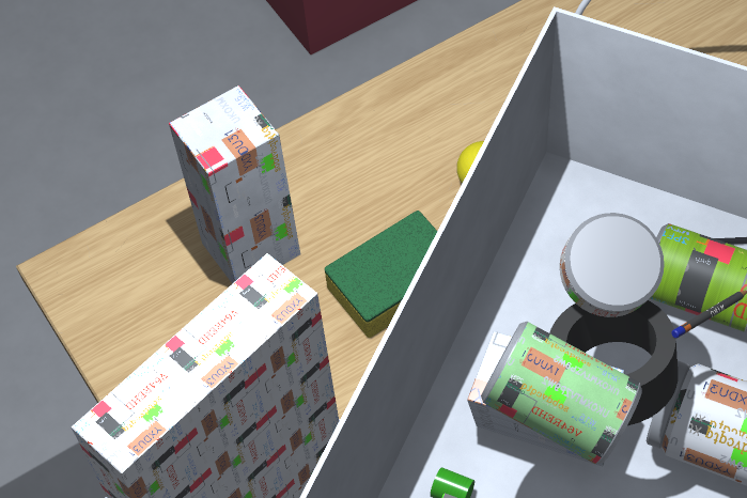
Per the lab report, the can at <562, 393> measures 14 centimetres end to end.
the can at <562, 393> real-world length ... 14 centimetres
